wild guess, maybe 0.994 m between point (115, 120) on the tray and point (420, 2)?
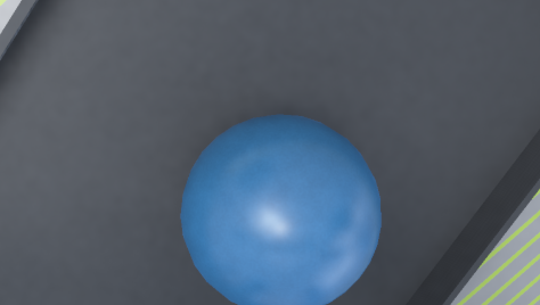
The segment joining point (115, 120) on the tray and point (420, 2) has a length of 0.123 m.
